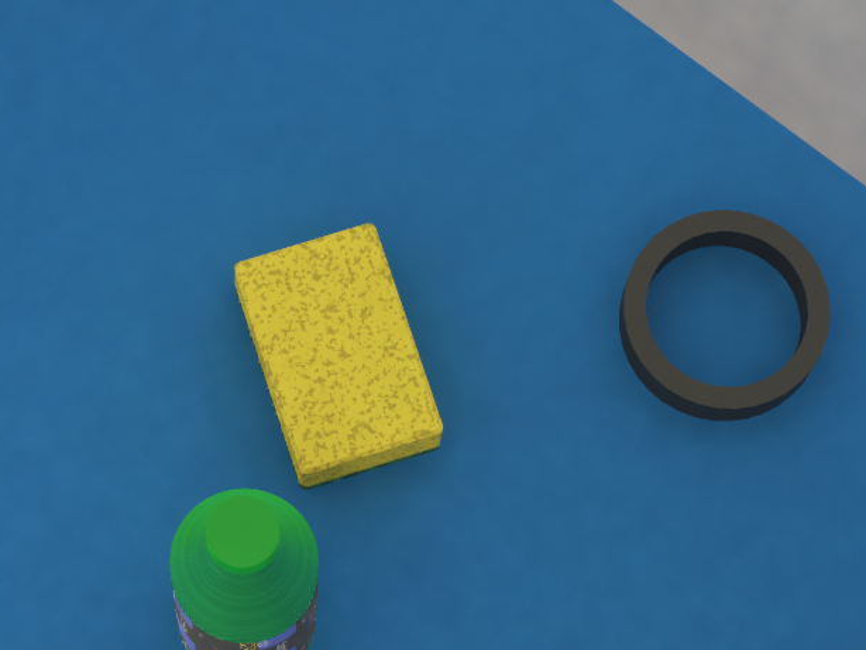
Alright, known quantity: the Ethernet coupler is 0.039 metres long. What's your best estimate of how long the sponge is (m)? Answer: 0.11
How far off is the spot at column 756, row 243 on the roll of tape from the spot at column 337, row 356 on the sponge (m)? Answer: 0.21
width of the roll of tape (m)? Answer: 0.1
